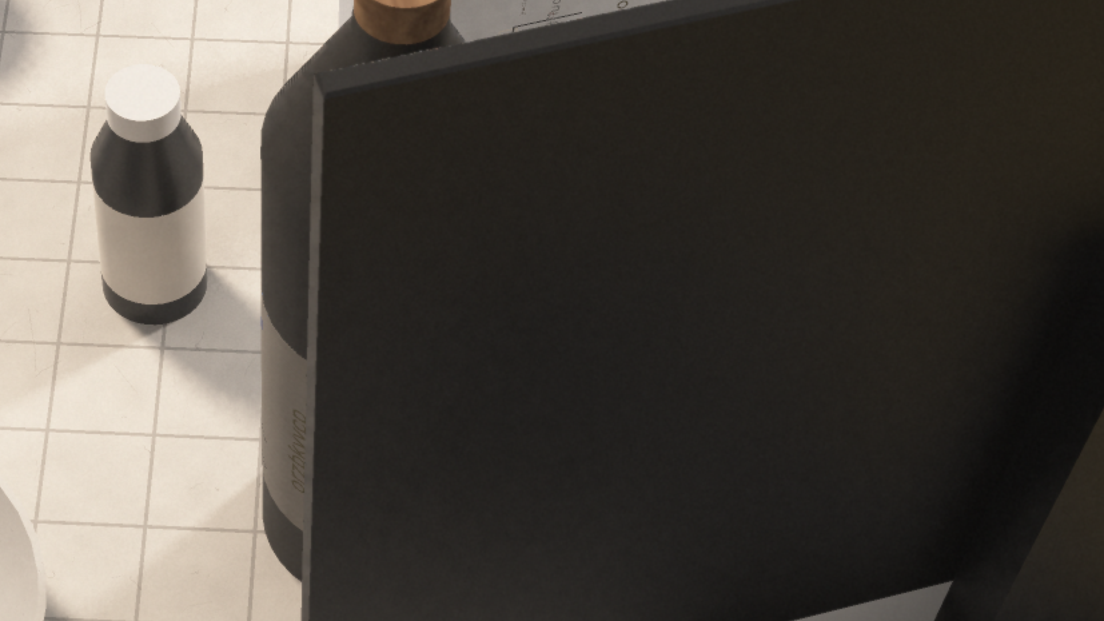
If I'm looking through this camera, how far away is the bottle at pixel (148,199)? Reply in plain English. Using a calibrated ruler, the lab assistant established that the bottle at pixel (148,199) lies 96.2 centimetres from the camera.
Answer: The camera is 96.2 centimetres from the bottle at pixel (148,199).
